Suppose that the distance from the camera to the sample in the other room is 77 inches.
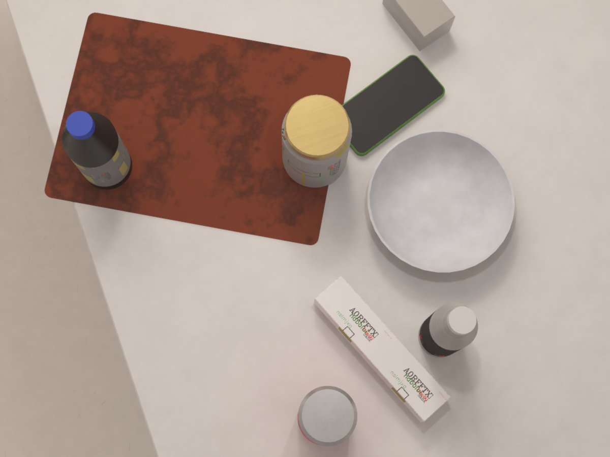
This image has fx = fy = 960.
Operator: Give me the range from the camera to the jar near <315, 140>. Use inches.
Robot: 44
